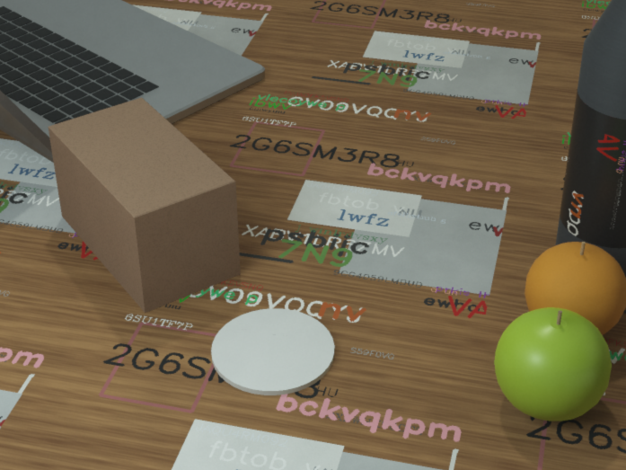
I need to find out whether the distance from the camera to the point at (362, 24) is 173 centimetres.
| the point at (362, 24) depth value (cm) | 127 |
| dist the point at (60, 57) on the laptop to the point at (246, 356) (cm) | 49 |
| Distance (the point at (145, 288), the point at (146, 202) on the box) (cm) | 7 |
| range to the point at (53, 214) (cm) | 98 |
